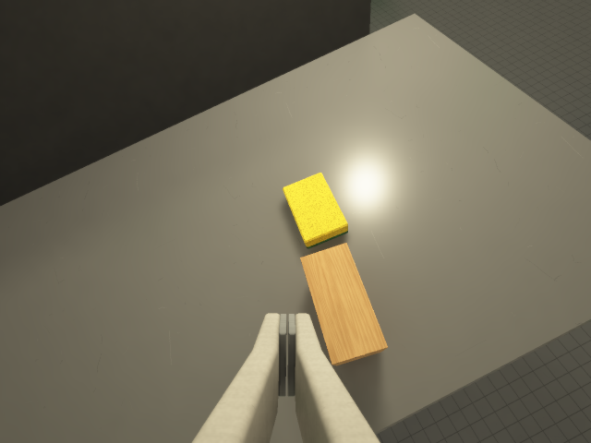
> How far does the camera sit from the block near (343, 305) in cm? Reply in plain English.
Relative to the camera, the block near (343, 305) sits at a depth of 28.8cm.
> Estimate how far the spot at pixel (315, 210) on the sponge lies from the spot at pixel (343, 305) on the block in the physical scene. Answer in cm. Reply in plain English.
The segment joining the spot at pixel (343, 305) on the block and the spot at pixel (315, 210) on the sponge has a length of 15.4cm.
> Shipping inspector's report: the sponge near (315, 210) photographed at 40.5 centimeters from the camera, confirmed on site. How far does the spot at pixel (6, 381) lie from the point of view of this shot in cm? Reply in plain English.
The distance from the camera to the spot at pixel (6, 381) is 40.2cm.
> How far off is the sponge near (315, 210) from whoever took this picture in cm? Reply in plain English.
The sponge near (315, 210) has a depth from the camera of 40.5cm.
